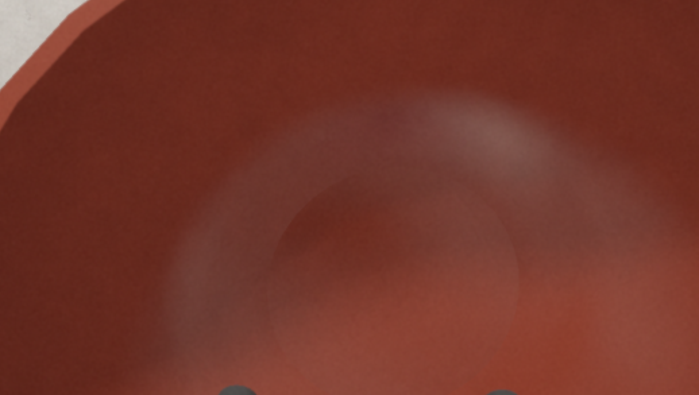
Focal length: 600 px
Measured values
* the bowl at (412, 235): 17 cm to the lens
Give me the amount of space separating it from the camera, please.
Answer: 17 cm
